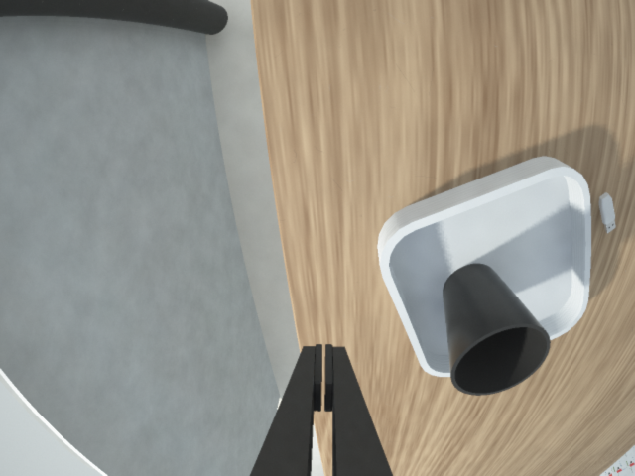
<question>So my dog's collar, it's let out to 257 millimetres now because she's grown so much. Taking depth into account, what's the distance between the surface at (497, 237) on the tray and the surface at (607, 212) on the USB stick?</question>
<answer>120 millimetres</answer>
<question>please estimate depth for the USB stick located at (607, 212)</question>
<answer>215 millimetres</answer>
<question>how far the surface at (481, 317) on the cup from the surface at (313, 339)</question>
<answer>178 millimetres</answer>
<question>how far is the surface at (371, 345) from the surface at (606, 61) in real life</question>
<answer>347 millimetres</answer>
